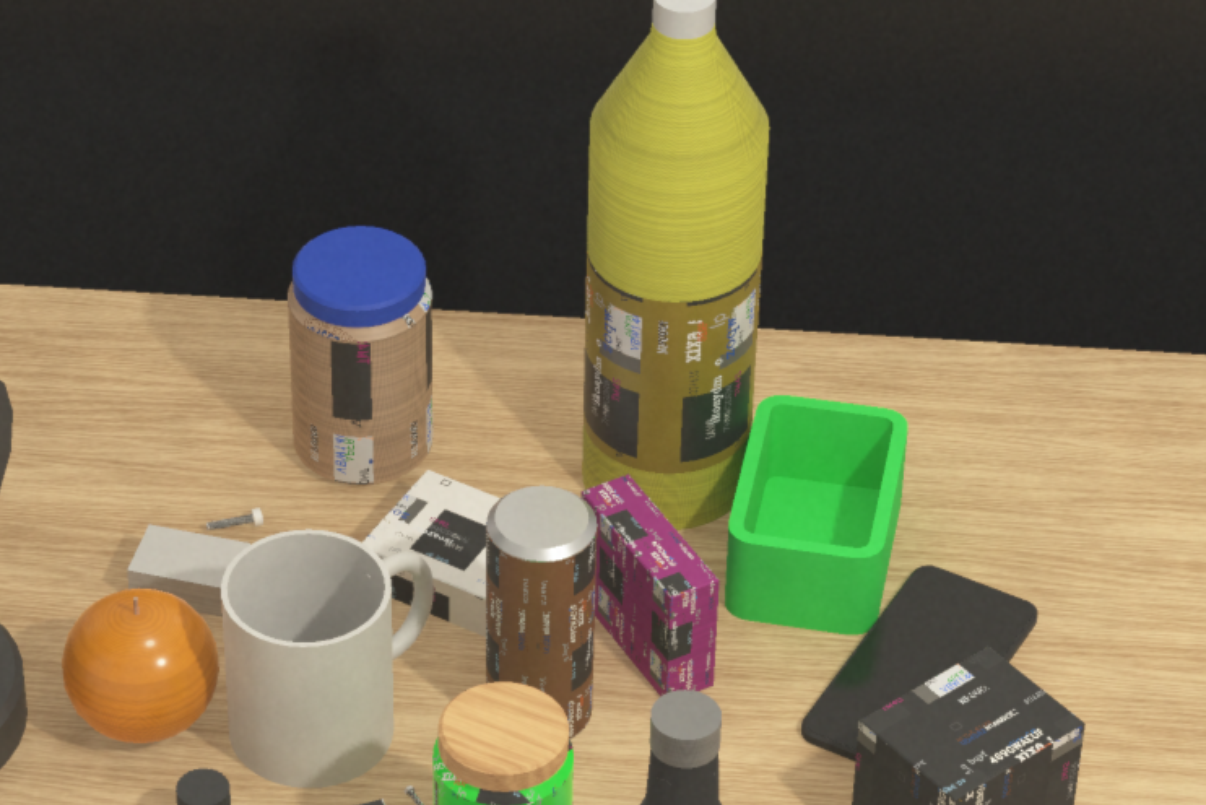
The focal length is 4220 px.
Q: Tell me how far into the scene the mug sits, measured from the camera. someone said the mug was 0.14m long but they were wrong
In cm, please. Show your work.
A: Actual size ≈ 12.6 cm
Opposite edges: (277, 783), (341, 536)
Size in the image = √((341 − 277)² + (783 − 536)²) = 255 px
Distance = focal length × actual size / size in the image = 4220 × 12.6 / 255 = 208.5 cm
